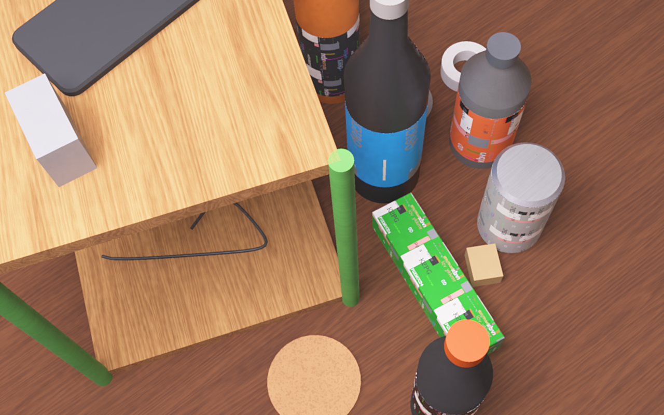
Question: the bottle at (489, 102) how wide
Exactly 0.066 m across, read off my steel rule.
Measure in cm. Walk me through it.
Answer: Actual size = 6.6 cm (from the question)
So the width is 6.6 cm.
